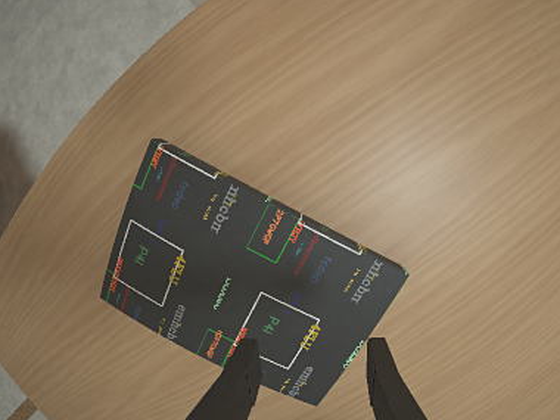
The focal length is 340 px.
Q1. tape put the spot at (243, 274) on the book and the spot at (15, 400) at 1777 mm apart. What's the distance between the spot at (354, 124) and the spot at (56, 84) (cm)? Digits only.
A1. 95.7

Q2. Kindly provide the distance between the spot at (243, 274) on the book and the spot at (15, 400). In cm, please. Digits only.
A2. 177.7

